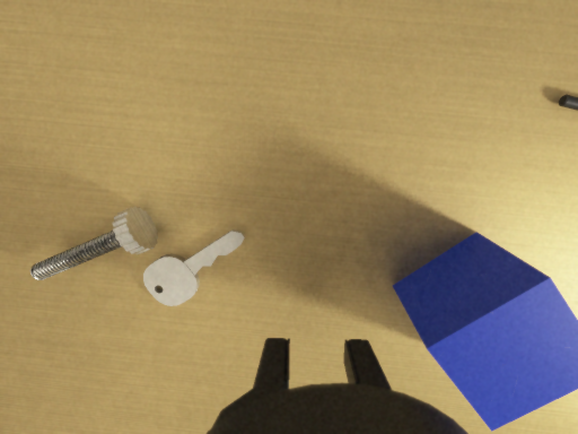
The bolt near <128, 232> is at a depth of 12.2 centimeters.
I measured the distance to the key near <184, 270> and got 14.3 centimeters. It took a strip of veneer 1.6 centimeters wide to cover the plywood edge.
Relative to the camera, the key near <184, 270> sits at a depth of 14.3 centimeters.
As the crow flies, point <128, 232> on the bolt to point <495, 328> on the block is 13.2 centimeters.
